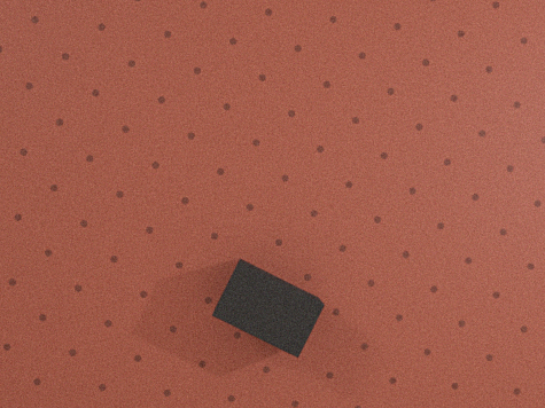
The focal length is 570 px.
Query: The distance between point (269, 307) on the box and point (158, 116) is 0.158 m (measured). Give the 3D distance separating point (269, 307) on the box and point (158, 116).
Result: 0.158 m
